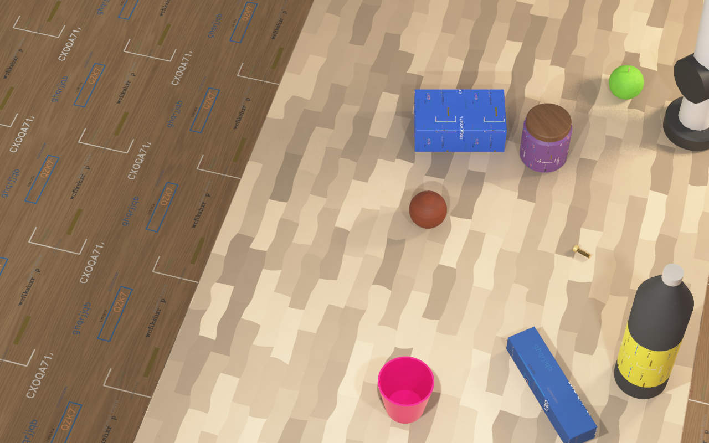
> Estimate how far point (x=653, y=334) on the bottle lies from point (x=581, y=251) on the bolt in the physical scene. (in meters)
0.34
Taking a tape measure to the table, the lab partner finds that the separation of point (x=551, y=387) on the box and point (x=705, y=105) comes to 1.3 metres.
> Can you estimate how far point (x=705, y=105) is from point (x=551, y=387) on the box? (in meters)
1.3
